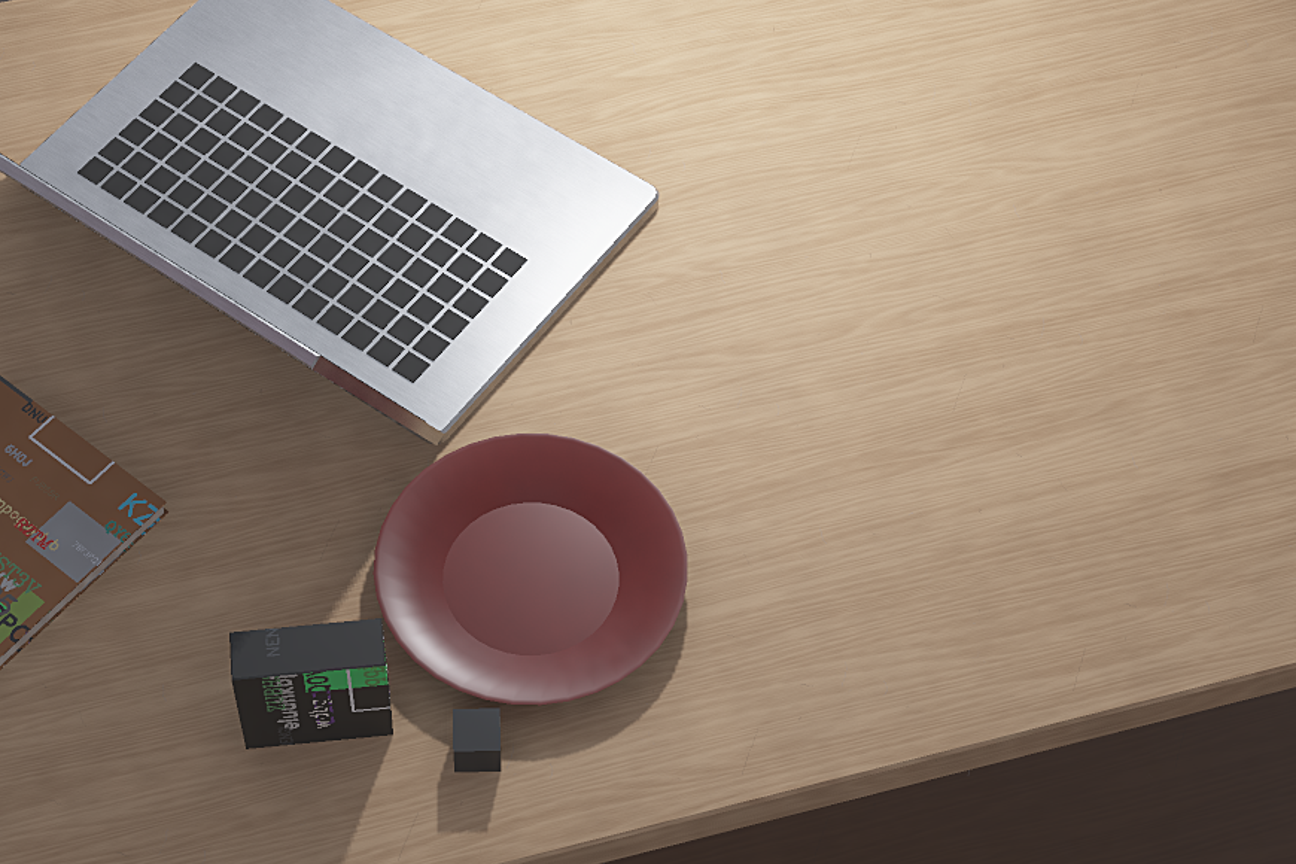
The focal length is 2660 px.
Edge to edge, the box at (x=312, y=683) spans 0.08 m.
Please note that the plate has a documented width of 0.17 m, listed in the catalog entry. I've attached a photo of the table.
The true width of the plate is 0.17 m.
